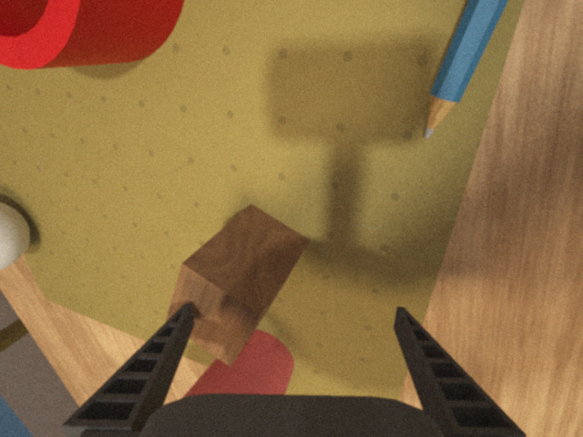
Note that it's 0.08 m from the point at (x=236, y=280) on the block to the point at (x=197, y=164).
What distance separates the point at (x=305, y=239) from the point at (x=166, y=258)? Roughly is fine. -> 0.12 m
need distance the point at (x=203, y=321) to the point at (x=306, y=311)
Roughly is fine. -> 0.08 m
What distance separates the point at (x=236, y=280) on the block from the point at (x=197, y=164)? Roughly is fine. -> 0.08 m
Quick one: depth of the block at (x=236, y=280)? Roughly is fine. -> 0.14 m
